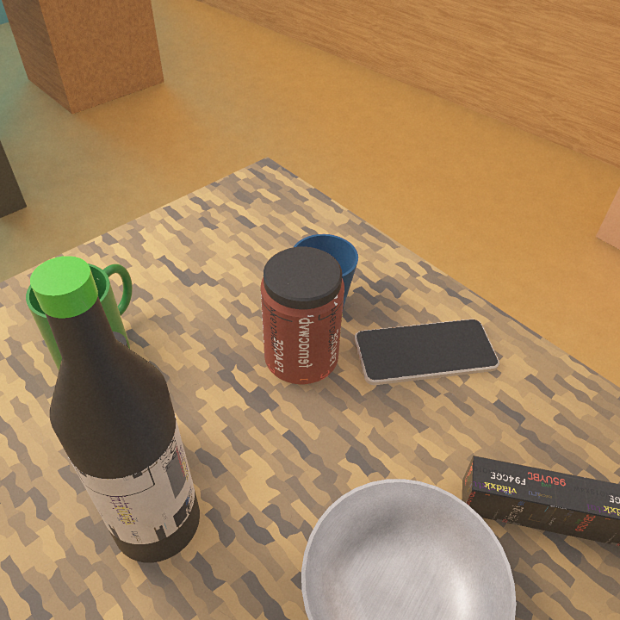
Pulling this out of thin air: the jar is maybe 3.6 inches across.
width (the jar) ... 3 inches
